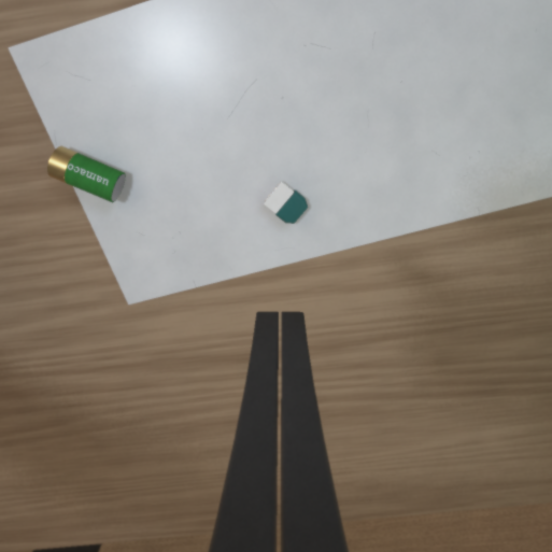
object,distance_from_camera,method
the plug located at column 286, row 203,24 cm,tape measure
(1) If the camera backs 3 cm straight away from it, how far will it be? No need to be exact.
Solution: 27 cm.
